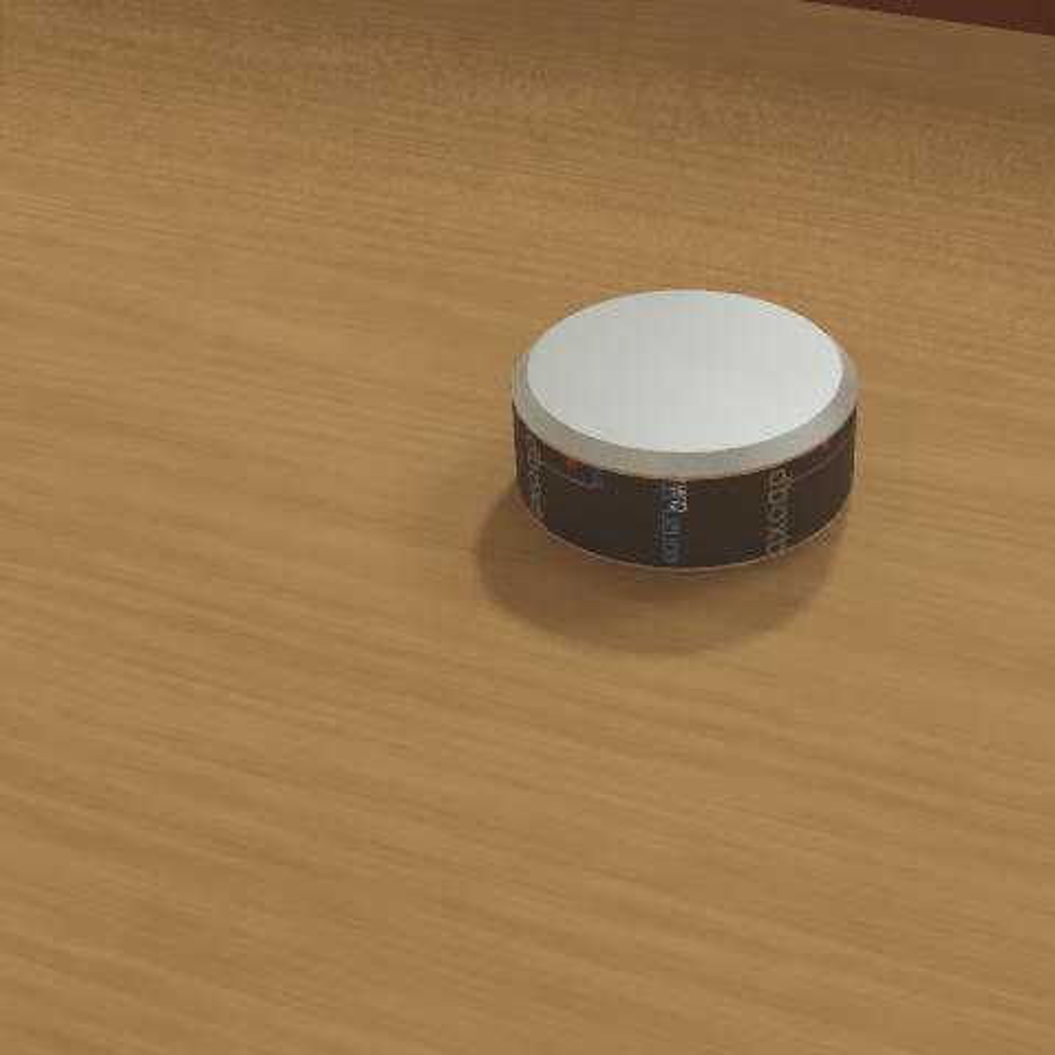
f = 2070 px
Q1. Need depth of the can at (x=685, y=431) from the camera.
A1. 48.2 centimetres

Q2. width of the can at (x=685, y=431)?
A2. 8.1 centimetres

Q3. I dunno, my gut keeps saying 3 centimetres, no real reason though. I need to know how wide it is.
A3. 8.1 centimetres

